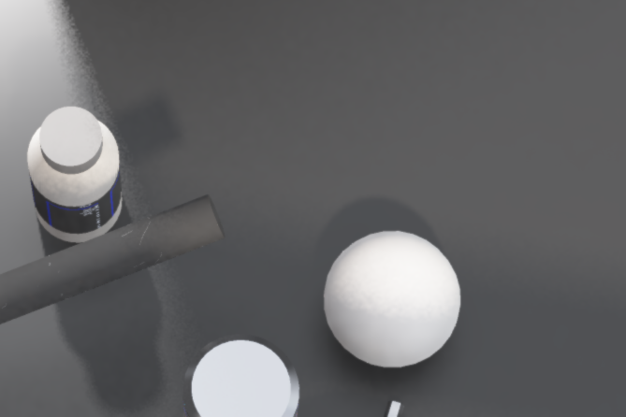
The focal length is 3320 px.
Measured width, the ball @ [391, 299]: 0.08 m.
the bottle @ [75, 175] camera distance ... 1.95 m
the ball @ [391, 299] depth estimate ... 1.94 m
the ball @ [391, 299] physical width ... 0.08 m
